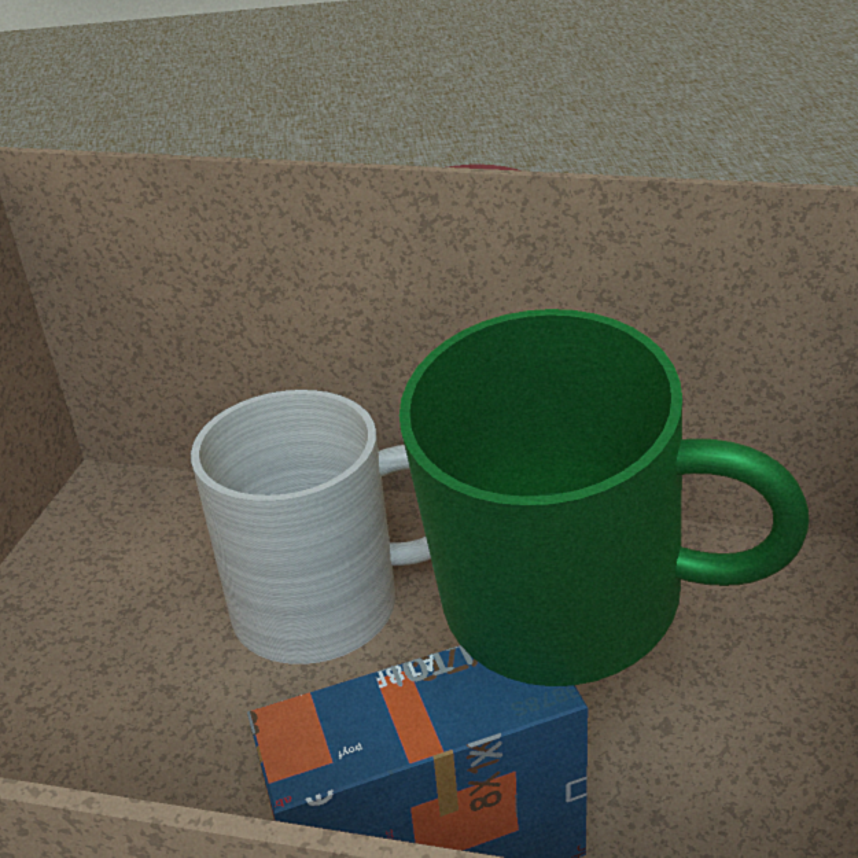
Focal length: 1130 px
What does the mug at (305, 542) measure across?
0.068m
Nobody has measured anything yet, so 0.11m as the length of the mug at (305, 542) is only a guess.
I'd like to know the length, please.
0.111m
